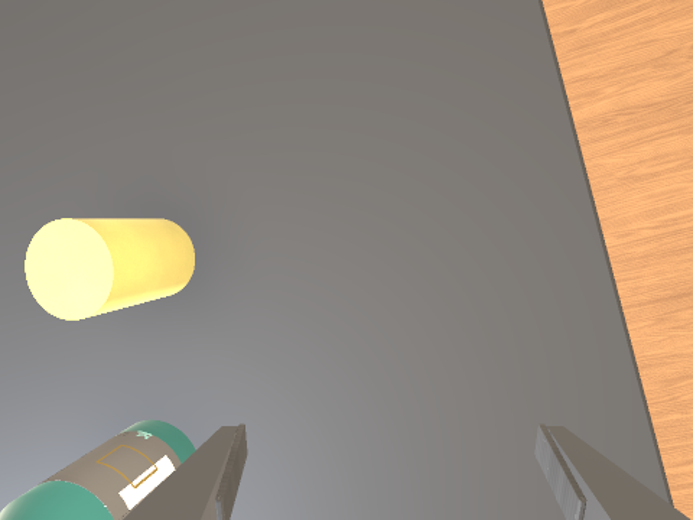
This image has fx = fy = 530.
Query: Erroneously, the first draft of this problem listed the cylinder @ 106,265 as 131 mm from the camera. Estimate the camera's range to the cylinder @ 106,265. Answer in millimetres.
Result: 202 mm
